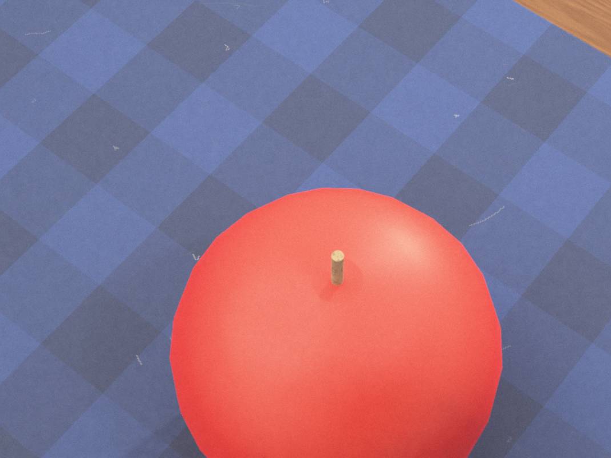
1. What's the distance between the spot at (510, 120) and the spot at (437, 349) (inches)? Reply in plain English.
4.8 inches
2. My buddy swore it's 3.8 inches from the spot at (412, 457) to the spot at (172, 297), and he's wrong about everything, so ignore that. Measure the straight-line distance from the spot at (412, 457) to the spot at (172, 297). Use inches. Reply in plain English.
I'd say 3.9 inches.
